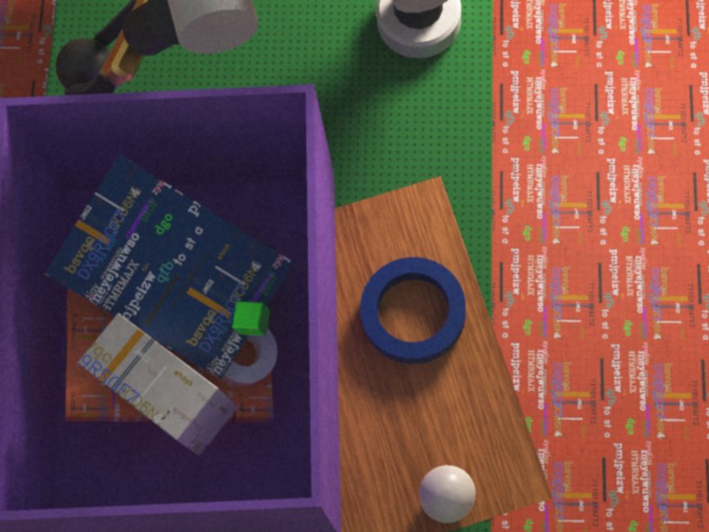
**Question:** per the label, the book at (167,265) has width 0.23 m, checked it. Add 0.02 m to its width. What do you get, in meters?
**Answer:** 0.25 m

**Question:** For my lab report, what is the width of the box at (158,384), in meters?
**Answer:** 0.08 m

